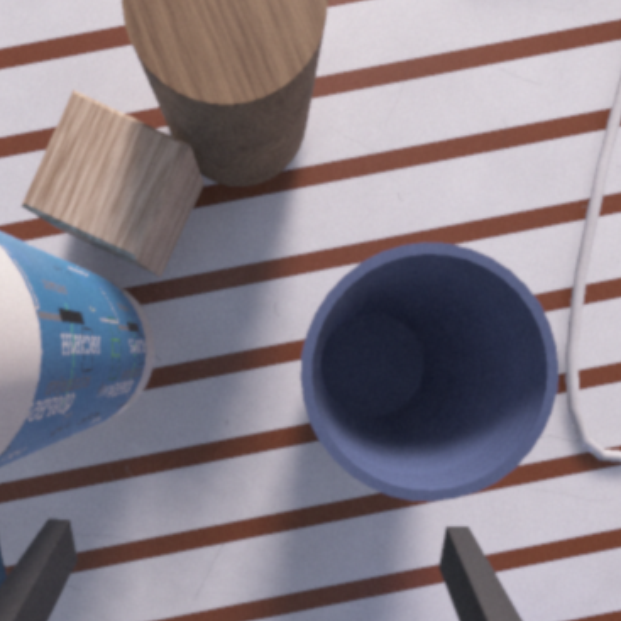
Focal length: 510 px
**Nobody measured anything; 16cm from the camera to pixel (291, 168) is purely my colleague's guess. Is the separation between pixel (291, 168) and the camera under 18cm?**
No

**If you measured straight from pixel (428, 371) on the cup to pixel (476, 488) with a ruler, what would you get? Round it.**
Approx. 7cm

